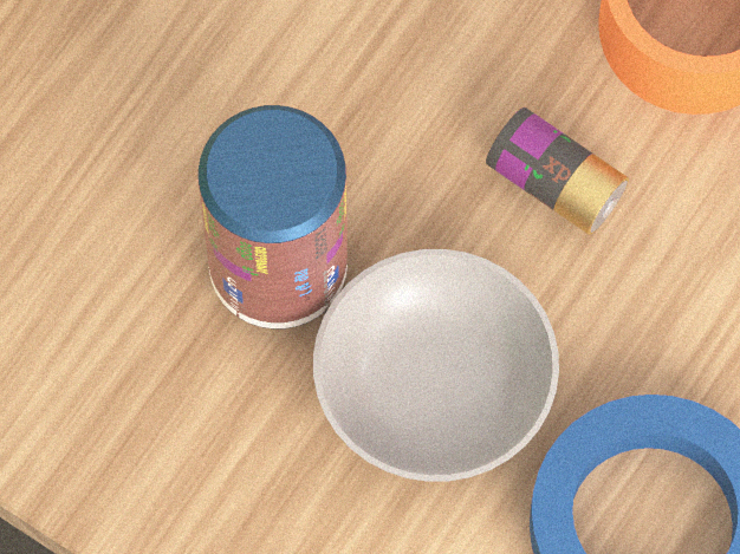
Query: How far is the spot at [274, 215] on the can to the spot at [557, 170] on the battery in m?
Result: About 0.17 metres.
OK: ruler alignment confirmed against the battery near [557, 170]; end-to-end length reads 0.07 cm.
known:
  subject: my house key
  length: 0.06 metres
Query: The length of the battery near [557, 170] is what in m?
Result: That 0.07 cm doesn't fit this picture. I'd estimate 0.07 metres.
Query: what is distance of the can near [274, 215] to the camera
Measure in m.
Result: About 1.44 metres.
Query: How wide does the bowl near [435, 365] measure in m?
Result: About 0.11 metres.
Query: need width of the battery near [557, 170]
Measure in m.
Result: About 0.03 metres.
